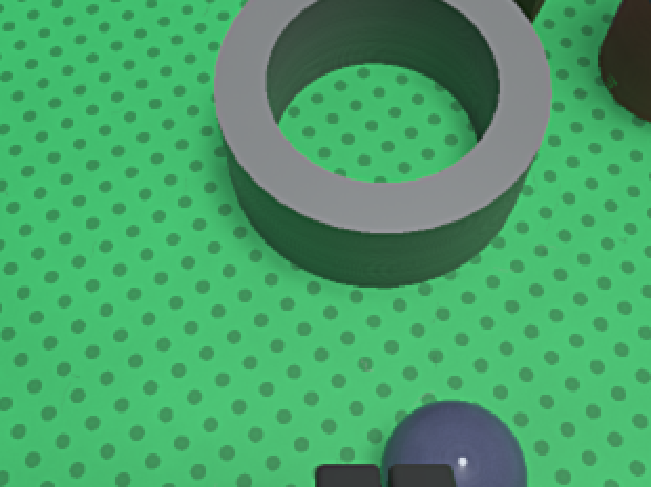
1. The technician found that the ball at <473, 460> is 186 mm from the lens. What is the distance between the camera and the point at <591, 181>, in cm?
24.5 centimetres
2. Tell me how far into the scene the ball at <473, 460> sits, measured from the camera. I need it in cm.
18.6 centimetres
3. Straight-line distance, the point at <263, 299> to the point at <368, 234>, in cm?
4.3 centimetres
